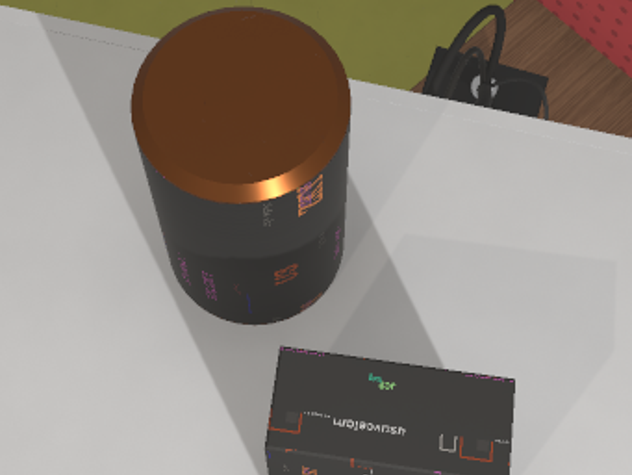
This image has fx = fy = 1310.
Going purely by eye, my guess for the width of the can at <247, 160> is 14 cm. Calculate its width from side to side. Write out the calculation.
Distance ≈ 38.9 cm
Opposite edges: (143, 165), (347, 165)
Size in pixels = 347 − 143 = 204 px
Real size = distance × size in pixels / focal length = 38.9 × 204 / 1310 = 6.1 cm
